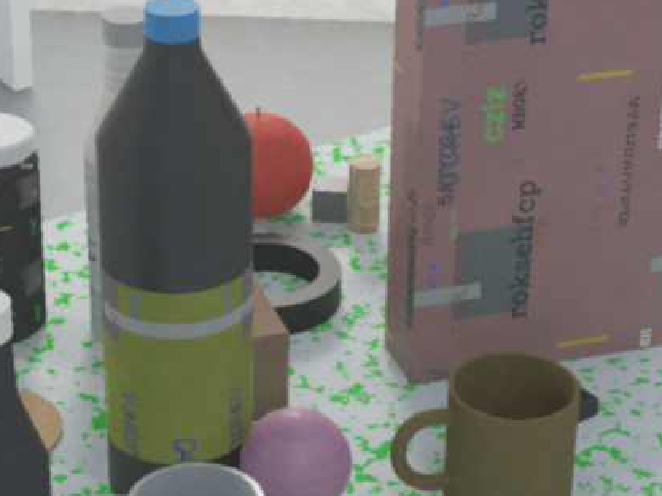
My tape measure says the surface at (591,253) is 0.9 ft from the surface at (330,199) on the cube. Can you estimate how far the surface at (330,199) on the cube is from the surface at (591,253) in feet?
The stated value is 0.9 ft.
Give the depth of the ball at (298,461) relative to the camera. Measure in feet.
4.3 ft.
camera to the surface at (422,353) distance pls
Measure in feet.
4.9 ft.
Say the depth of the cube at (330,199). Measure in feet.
The camera is 5.5 ft from the cube at (330,199).
